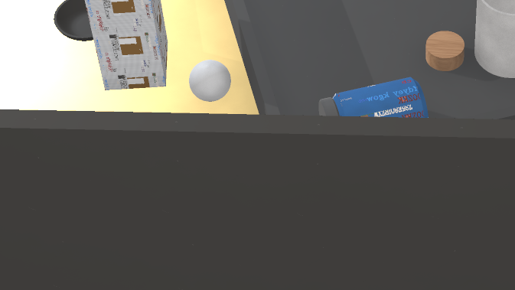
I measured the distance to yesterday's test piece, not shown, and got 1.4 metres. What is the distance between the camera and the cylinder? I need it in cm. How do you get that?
Physical size ≈ 4.5 cm
Endpoints: (426, 50), (464, 50)
Apparent size = 464 − 426 = 38 px
Focal length ≈ 1410 px
Distance = focal length × physical size / apparent size = 1410 × 4.5 / 38 = 167.0 cm
